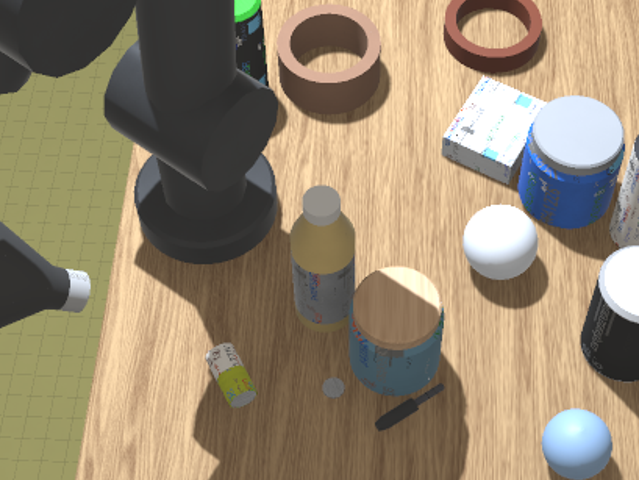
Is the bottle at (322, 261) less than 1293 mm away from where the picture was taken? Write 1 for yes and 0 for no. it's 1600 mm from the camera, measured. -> 0
